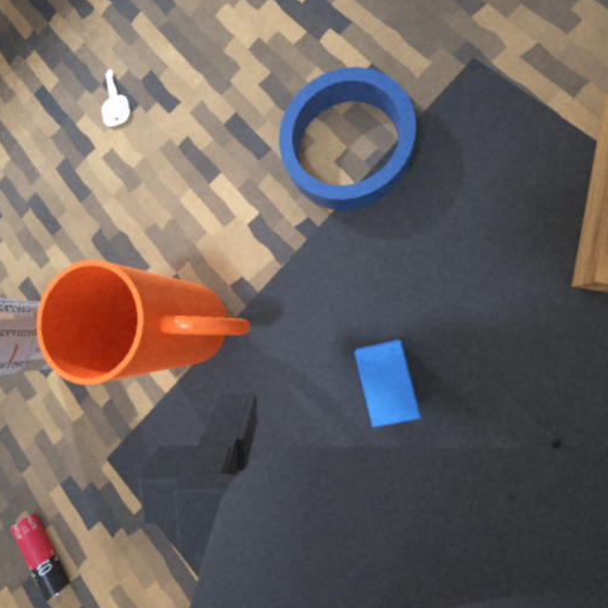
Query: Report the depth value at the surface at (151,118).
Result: 31.2 centimetres
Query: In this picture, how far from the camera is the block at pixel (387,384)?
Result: 22.1 centimetres
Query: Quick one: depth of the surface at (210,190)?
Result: 29.6 centimetres
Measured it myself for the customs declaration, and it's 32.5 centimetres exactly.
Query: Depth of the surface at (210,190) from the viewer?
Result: 32.5 centimetres
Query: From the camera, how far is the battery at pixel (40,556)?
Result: 31.6 centimetres
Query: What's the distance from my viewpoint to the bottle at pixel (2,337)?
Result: 25 centimetres
